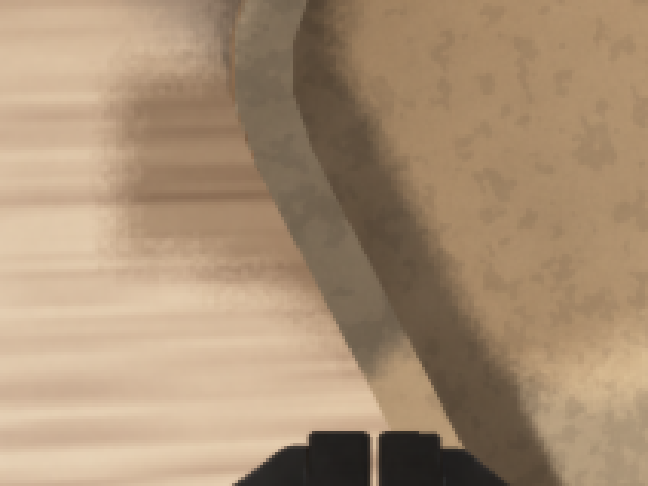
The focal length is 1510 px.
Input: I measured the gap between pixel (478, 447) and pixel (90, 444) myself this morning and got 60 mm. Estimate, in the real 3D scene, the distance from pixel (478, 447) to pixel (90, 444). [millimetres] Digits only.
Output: 60
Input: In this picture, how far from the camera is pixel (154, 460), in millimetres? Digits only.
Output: 236
